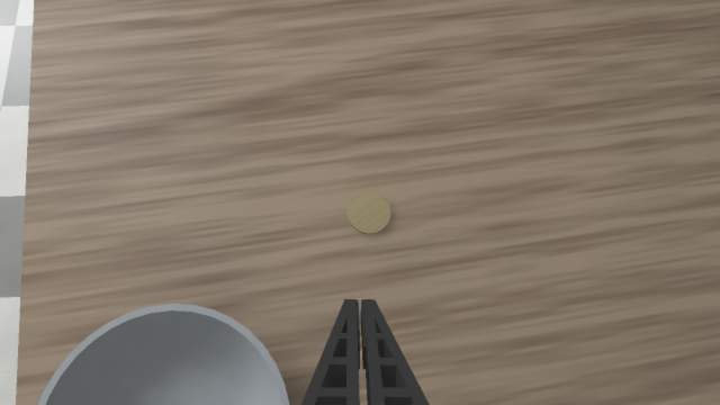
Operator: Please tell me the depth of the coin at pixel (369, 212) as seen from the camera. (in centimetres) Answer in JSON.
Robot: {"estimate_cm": 23.5}
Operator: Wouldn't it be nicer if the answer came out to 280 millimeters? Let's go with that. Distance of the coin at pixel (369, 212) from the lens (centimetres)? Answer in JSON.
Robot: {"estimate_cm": 23.5}
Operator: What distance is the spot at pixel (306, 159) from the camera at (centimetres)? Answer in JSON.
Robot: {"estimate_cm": 24.3}
